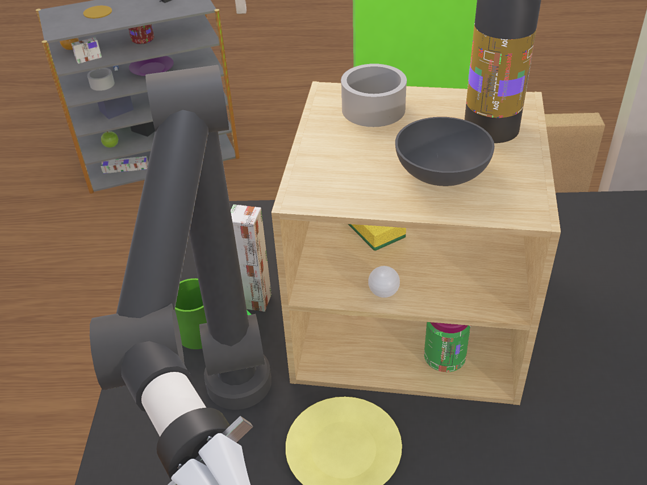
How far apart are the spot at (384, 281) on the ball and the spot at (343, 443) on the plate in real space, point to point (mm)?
About 240 mm.
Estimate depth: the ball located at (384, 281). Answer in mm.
970 mm or so.
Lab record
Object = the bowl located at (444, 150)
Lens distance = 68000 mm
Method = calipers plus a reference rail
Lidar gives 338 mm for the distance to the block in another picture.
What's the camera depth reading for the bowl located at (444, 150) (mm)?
About 960 mm, going by the photo. Is 68000 mm a typo?
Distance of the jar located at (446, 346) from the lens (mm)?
I'd estimate 1056 mm.
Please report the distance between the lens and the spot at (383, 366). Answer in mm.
Somewhere near 1116 mm.
